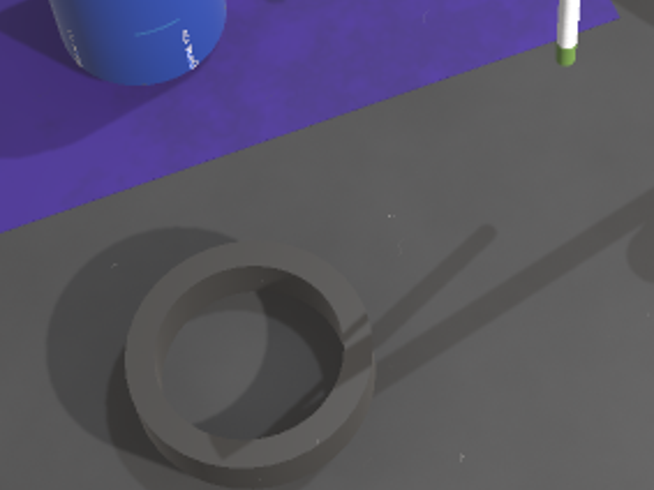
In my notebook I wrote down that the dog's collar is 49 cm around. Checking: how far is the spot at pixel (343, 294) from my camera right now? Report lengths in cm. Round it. 82 cm
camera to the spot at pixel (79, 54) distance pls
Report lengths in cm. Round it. 88 cm
